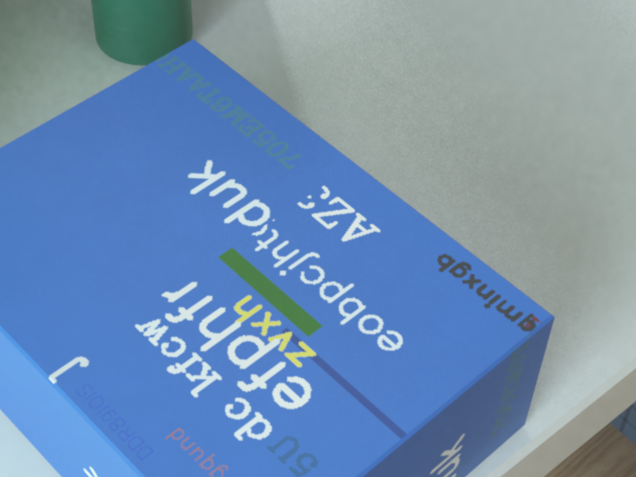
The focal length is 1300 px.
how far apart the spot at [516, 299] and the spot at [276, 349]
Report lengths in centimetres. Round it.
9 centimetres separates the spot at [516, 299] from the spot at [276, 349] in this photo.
9 centimetres

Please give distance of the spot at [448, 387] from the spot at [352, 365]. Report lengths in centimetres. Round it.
3 centimetres

